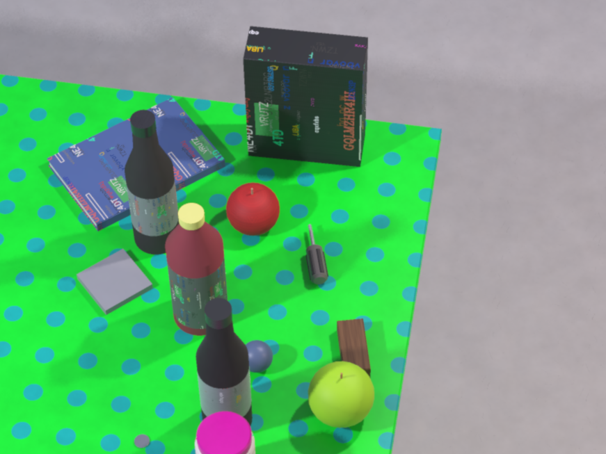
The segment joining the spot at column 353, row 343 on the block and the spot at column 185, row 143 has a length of 0.39 meters.
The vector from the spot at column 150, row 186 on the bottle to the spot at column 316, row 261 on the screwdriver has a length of 0.23 meters.
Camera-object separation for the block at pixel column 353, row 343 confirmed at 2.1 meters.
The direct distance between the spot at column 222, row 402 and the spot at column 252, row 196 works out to 0.32 meters.
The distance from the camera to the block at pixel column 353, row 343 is 2.1 meters.
